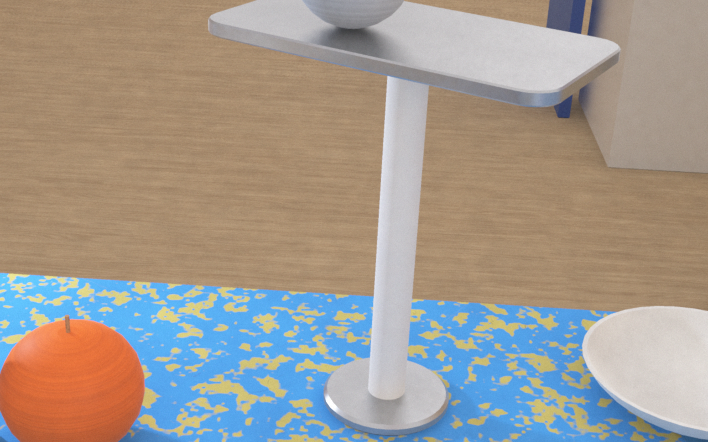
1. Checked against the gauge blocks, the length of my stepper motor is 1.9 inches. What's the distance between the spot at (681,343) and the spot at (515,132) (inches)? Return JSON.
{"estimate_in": 98.7}
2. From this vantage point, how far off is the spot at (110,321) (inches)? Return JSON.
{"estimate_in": 29.2}
